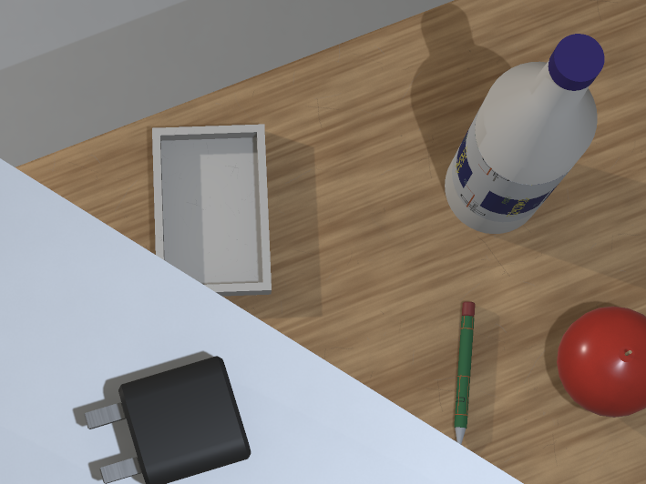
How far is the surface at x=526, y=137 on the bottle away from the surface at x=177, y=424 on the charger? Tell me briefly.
Looks like 19 in.
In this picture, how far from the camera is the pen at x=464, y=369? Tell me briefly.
Estimated at 46.3 in.
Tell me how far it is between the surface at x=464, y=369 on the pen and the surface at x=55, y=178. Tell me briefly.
That's roughly 13.8 in.
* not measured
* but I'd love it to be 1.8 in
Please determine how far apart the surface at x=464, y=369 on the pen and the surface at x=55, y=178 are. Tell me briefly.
Approximately 13.8 in.
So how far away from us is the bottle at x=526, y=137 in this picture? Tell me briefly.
39.6 in or so.
